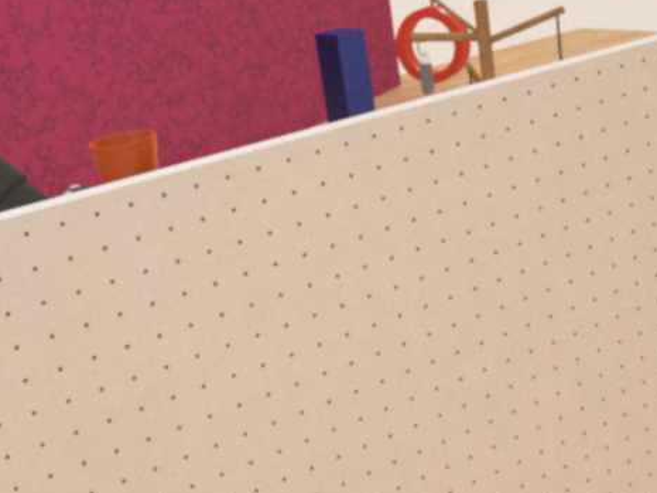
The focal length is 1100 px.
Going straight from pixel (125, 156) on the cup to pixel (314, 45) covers 175.2 inches.
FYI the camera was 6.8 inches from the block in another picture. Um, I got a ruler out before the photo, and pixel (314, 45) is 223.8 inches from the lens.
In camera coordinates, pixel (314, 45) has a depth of 223.8 inches.
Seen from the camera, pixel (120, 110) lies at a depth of 179.3 inches.
